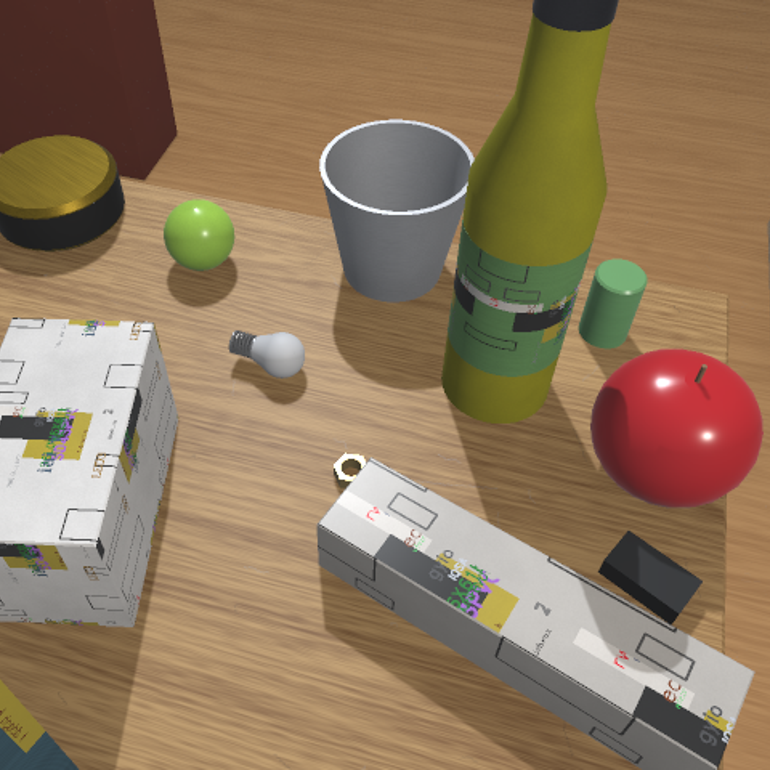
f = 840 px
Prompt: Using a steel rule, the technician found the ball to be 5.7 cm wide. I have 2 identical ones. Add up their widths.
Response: It works out to 11.4 cm.

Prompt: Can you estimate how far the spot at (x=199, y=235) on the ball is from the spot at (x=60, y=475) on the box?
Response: It comes to 28.2 cm.

